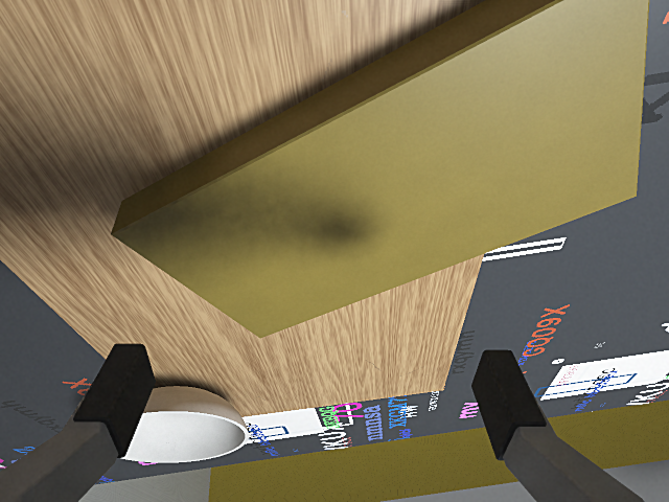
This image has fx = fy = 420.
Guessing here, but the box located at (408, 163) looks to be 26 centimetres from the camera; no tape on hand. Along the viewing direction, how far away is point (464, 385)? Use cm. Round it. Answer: 39 centimetres
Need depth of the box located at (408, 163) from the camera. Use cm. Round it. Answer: 16 centimetres
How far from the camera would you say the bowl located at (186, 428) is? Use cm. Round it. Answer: 37 centimetres
